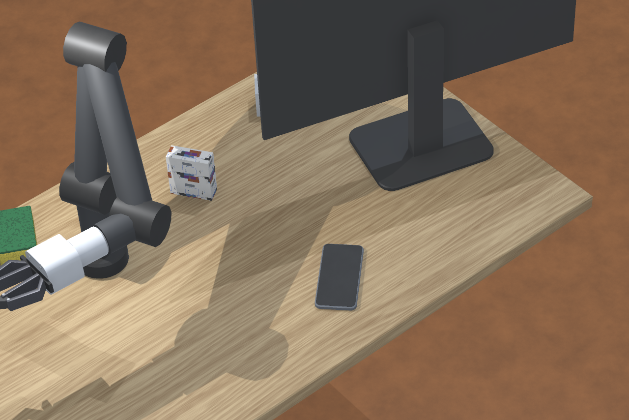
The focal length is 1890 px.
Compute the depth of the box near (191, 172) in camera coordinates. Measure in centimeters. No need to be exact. 321 centimetres
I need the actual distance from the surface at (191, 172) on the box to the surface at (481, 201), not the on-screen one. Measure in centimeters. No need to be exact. 50 centimetres
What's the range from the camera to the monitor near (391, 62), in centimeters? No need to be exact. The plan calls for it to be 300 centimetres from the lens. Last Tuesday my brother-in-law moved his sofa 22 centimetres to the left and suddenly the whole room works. 316 centimetres
